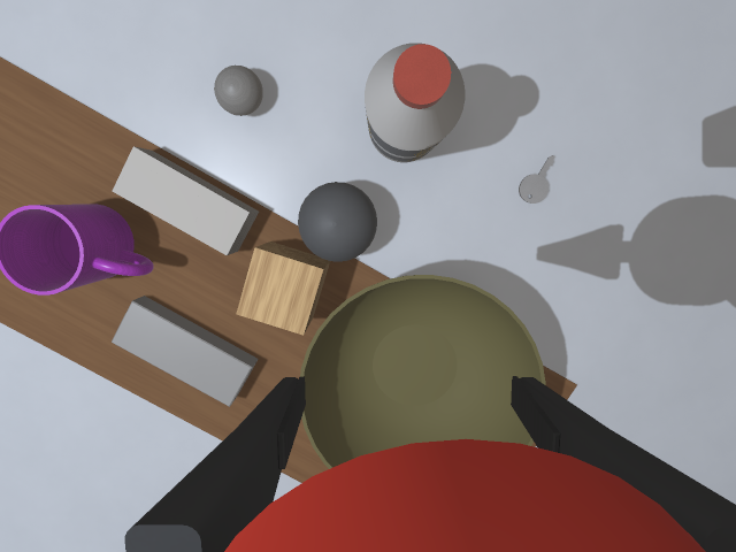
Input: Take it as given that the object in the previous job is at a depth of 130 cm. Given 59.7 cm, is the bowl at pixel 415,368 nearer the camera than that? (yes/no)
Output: yes
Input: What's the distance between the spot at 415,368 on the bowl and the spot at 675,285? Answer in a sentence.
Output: The distance from the spot at 415,368 on the bowl to the spot at 675,285 is 25.1 cm.
